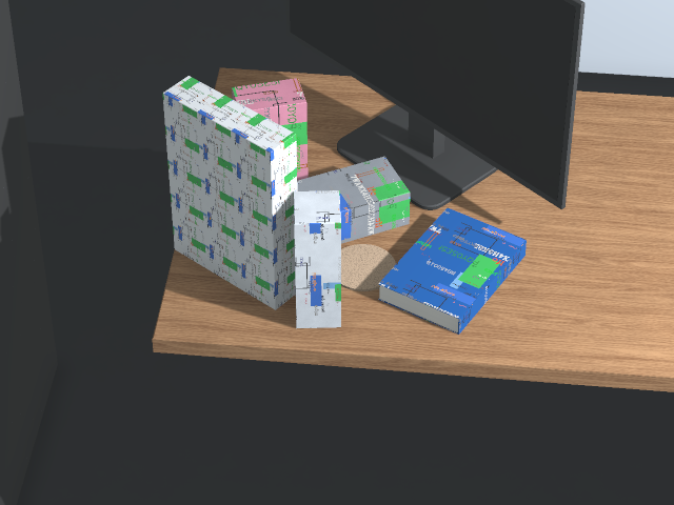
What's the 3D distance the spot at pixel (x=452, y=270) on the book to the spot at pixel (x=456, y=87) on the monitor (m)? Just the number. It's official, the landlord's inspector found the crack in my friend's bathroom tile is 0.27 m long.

0.3

